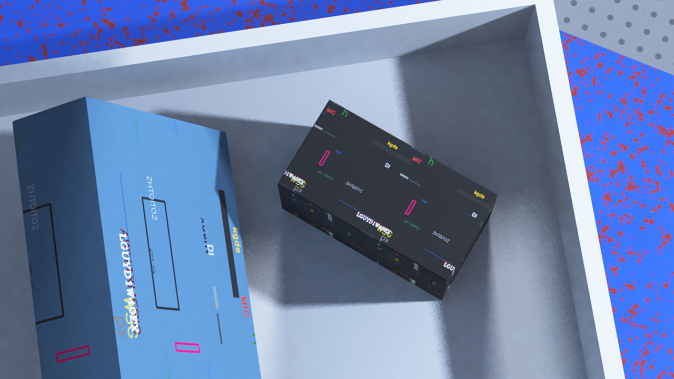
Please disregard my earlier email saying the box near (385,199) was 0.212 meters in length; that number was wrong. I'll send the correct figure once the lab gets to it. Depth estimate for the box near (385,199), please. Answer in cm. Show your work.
Actual size ≈ 12.5 cm
Edge pixels: (298, 149), (471, 248)
Size in pixels = √((471 - 298)² + (248 - 149)²) = 199 px
Focal length ≈ 1770 px
Distance from the camera = focal length × actual size / size in pixels = 1770 × 12.5 / 199 = 111.2 cm
